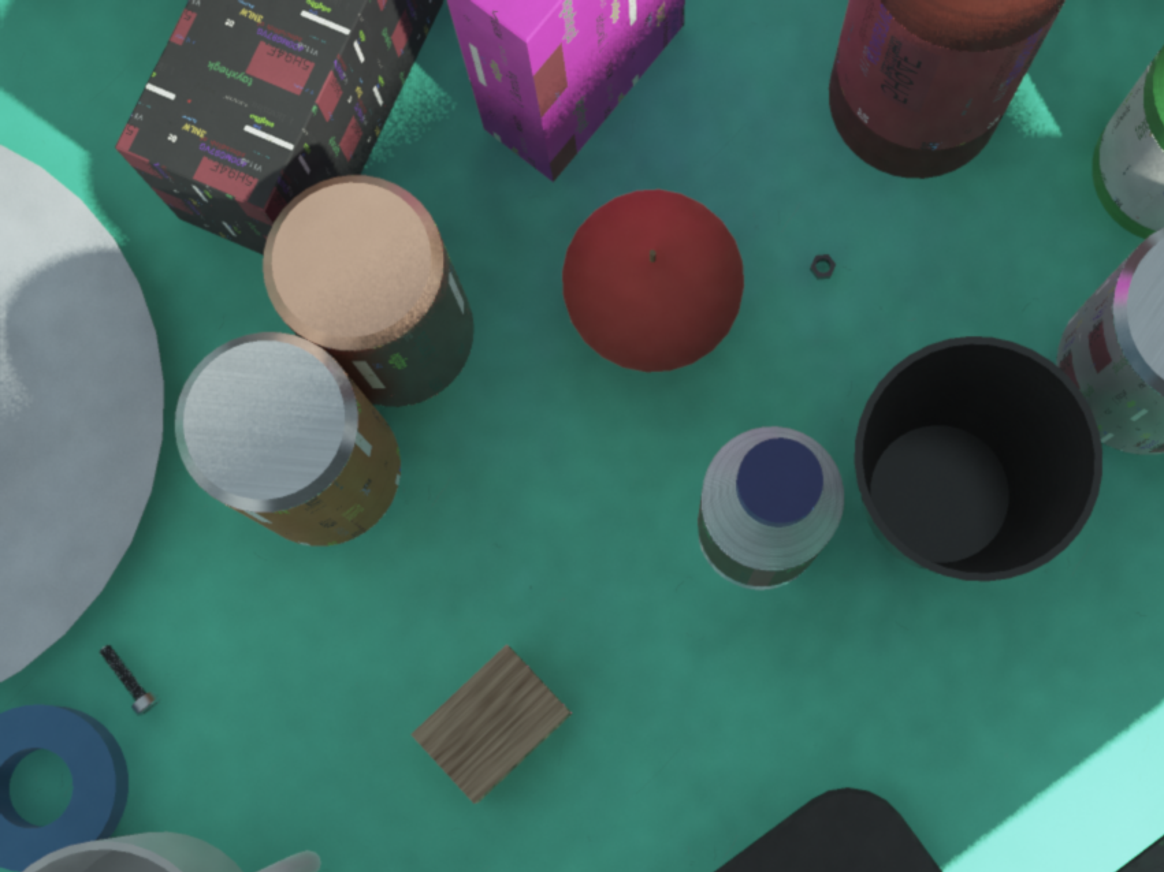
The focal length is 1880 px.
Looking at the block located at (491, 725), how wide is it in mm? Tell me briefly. Roughly 52 mm.
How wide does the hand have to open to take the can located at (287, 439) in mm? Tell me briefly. It's about 64 mm across.
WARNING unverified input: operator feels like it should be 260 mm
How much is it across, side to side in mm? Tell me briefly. I'd estimate 64 mm.
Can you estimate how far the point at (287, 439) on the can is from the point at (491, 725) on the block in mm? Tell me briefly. I'd say 156 mm.
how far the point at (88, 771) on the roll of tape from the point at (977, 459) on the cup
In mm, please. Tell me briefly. They're about 386 mm apart.
